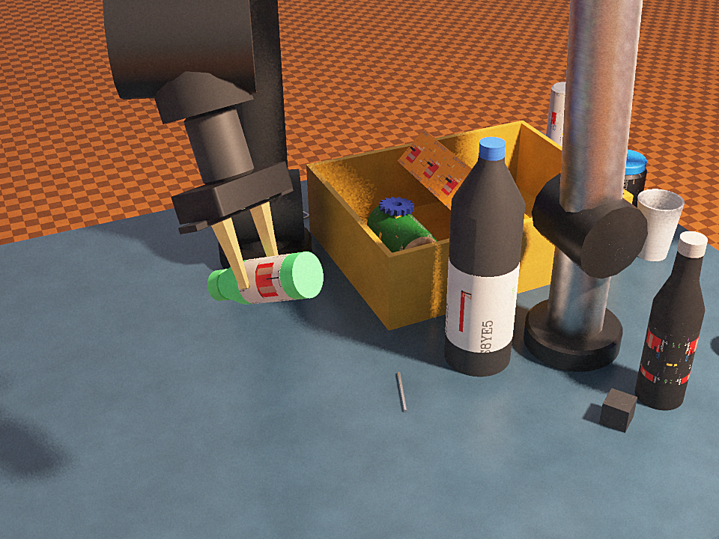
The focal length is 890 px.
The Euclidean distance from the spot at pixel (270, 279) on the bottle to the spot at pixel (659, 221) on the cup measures 29 inches.
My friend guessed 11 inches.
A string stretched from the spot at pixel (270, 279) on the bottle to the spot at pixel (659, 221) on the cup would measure 29 inches.
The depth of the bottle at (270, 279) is 32 inches.
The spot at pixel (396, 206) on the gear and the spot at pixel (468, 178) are 13 inches apart.
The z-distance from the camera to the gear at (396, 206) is 53 inches.
